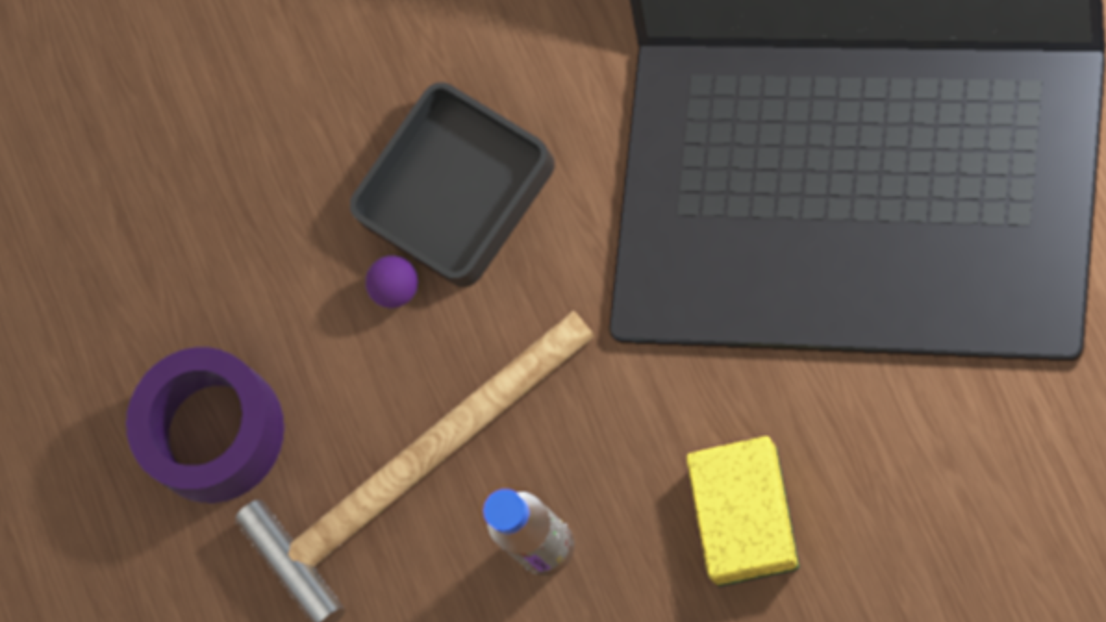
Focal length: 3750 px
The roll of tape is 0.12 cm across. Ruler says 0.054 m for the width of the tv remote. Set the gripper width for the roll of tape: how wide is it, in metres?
That 0.12 cm doesn't fit this picture. I'd estimate 0.12 m.
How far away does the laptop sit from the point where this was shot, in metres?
2.81 m, roughly.
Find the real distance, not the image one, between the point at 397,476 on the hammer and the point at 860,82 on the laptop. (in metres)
I'd say 0.46 m.
